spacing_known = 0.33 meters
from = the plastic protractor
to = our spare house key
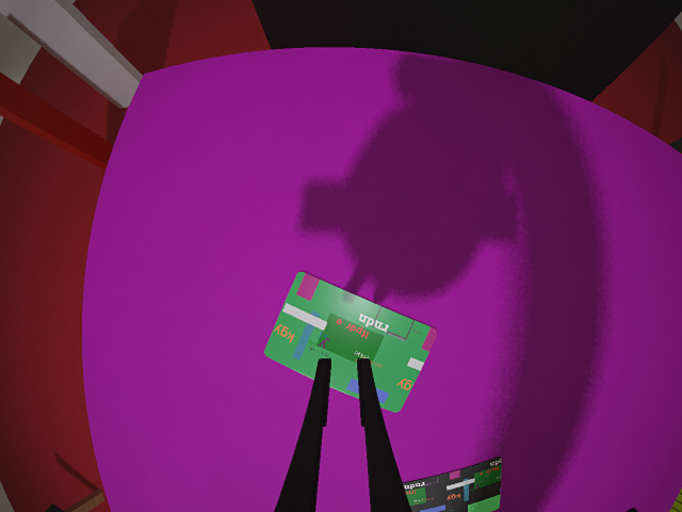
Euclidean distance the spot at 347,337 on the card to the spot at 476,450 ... 0.11 meters
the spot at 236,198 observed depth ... 0.17 meters
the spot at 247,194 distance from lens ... 0.17 meters
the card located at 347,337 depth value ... 0.15 meters
